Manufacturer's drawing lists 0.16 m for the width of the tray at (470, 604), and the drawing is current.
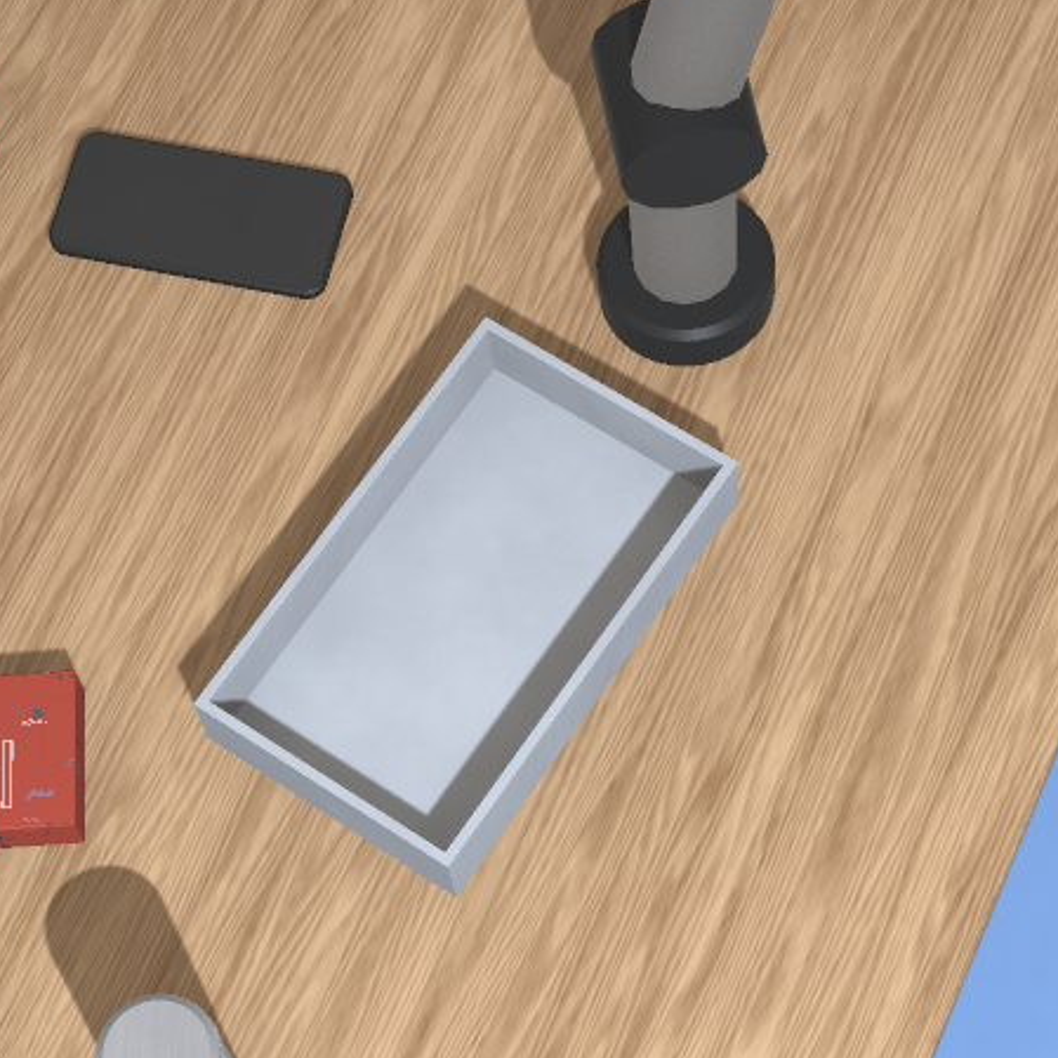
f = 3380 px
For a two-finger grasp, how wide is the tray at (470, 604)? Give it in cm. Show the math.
Real span ≈ 16.0 cm, as given
So the width is 16.0 cm.
